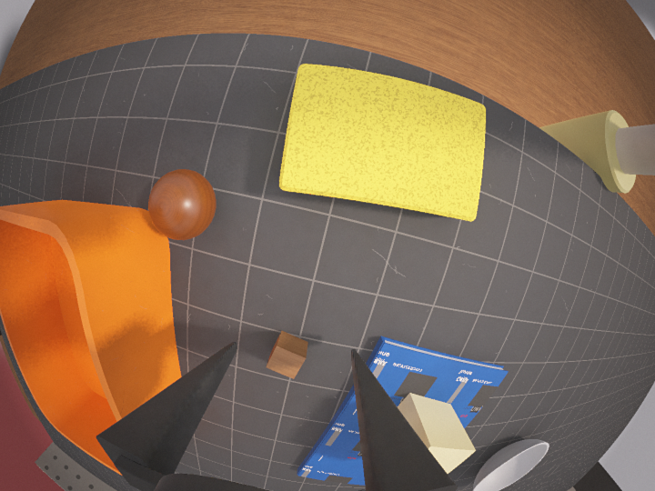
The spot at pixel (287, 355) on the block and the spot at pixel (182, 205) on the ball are 111 millimetres apart.
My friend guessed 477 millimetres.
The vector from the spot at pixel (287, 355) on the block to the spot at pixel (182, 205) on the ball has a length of 111 millimetres.
